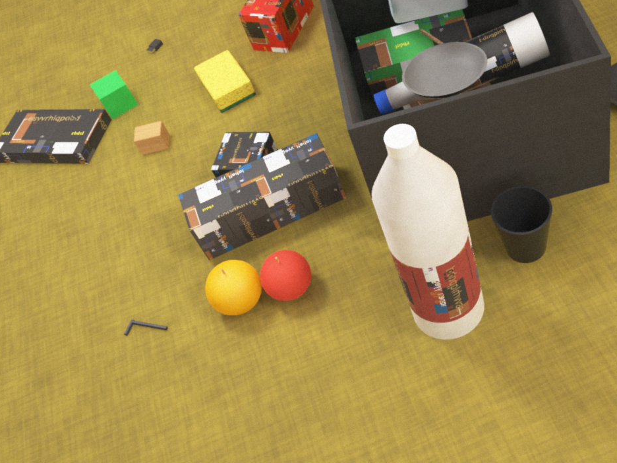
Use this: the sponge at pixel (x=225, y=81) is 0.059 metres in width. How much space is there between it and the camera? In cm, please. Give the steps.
Actual span ≈ 5.9 cm (as stated)
Endpoints: (207, 90), (243, 71)
Apparent span = √((243 − 207)² + (90 − 71)²) = 41 px
Focal length ≈ 810 px
Distance from the camera = focal length × actual span / apparent span = 810 × 5.9 / 41 = 116.6 cm
